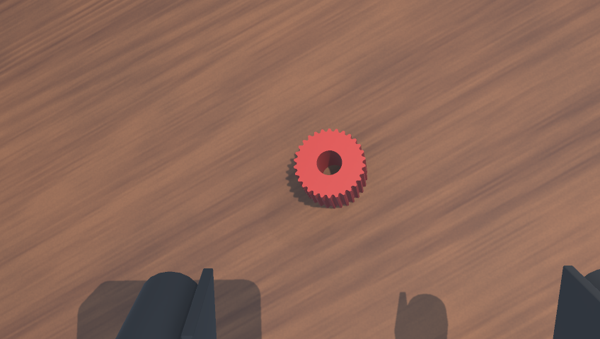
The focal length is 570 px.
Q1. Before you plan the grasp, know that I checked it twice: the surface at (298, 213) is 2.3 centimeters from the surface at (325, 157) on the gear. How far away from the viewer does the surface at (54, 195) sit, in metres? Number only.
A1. 0.212

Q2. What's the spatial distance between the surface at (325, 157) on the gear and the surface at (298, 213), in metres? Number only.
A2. 0.023

